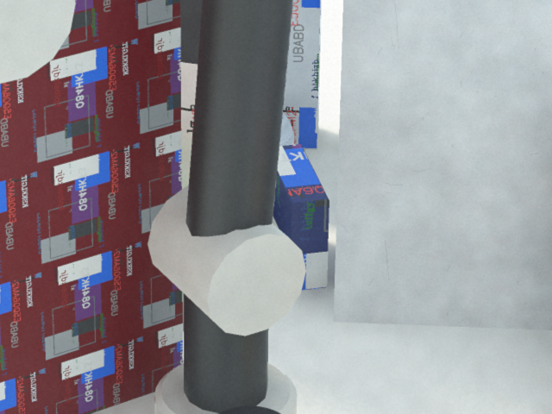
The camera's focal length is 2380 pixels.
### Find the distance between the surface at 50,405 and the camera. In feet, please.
4.9 ft

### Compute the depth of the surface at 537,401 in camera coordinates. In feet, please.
5 ft

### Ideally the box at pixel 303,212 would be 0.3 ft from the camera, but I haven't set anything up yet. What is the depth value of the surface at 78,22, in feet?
4.5 ft

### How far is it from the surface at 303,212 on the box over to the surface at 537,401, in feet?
0.7 ft

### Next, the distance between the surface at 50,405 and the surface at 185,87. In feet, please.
0.8 ft

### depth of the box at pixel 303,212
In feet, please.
5.3 ft

